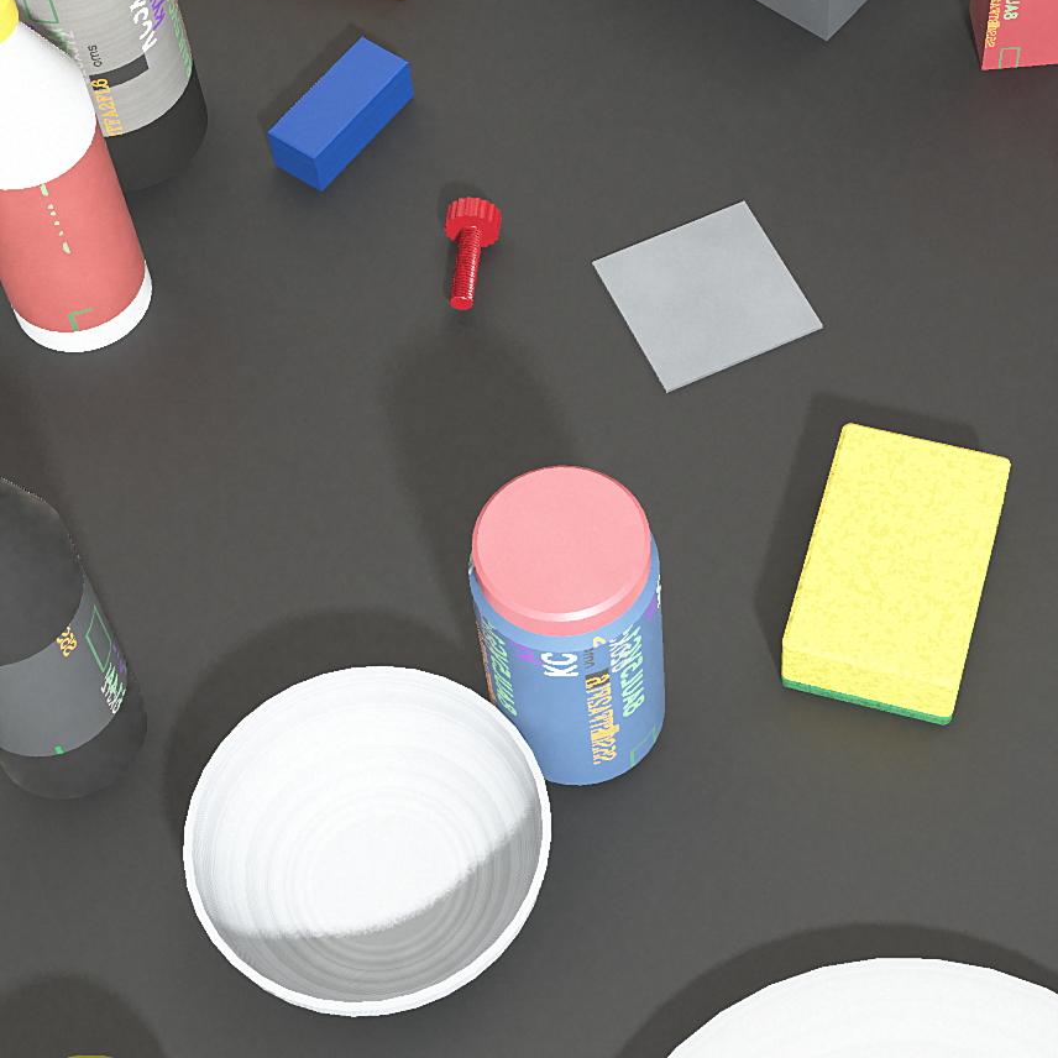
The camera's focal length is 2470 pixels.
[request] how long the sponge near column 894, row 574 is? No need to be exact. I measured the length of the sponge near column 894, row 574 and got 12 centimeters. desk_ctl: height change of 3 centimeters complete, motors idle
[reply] 12 centimeters
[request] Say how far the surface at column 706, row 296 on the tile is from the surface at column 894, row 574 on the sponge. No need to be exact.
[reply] 19 centimeters
